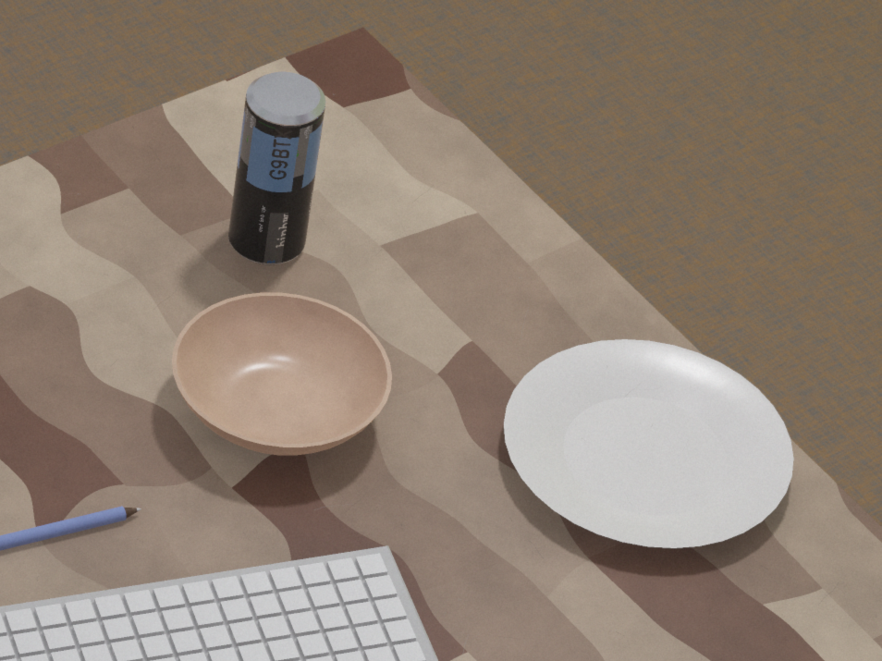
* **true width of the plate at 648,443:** 0.19 meters
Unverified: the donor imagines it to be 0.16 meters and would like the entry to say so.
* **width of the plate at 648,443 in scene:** 0.19 meters
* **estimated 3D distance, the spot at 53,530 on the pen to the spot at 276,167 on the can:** 0.31 meters
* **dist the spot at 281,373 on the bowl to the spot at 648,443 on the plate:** 0.25 meters
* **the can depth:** 2.83 meters
